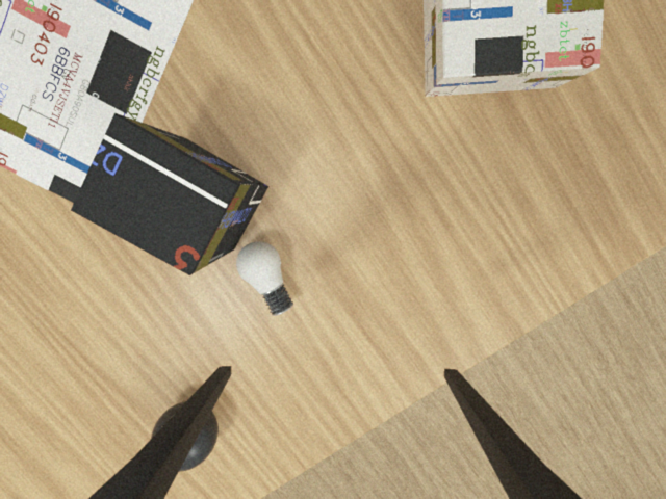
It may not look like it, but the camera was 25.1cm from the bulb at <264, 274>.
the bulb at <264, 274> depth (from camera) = 25.1cm.
